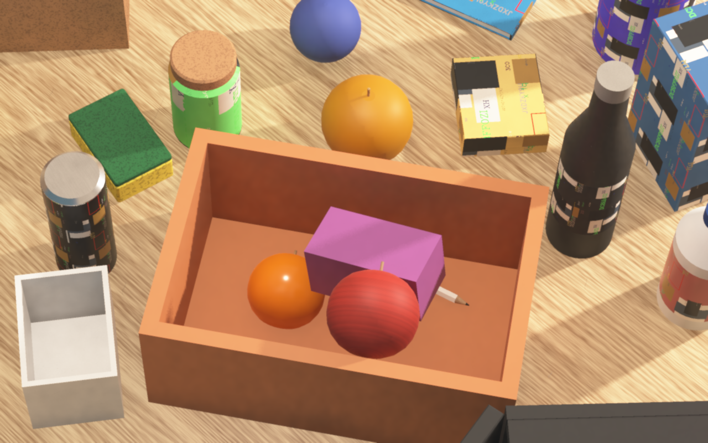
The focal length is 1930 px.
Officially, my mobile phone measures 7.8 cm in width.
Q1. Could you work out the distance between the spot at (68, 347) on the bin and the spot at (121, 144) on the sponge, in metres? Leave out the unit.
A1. 0.19

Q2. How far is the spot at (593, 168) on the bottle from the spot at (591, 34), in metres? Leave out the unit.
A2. 0.29

